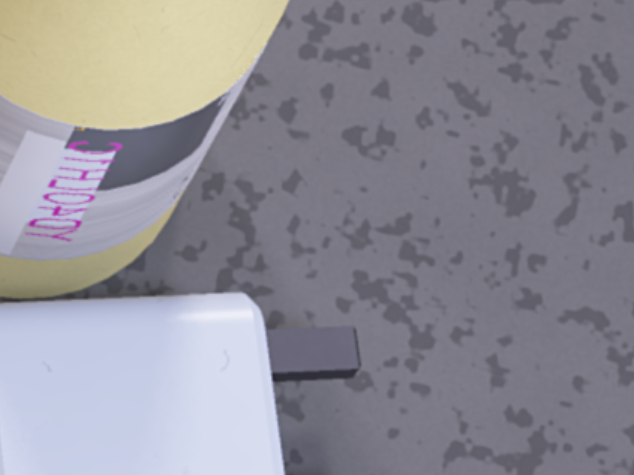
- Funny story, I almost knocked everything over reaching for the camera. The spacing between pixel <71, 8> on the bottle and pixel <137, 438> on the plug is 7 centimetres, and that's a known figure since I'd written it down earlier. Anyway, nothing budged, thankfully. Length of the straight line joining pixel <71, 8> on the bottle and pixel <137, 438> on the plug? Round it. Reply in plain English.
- It's 7 centimetres, as stated.
